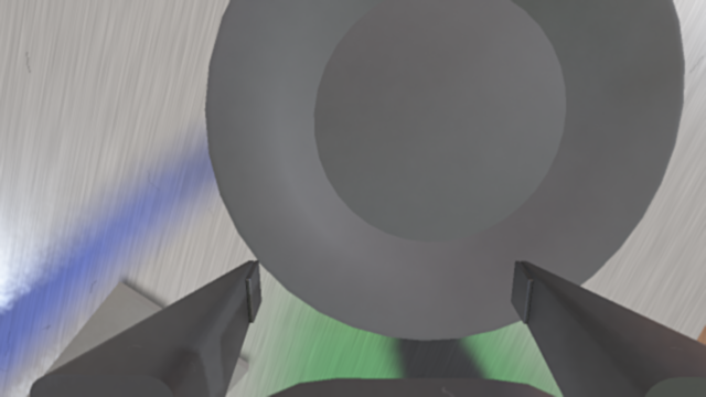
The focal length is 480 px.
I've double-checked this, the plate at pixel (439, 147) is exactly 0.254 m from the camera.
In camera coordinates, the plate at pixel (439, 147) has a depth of 0.254 m.
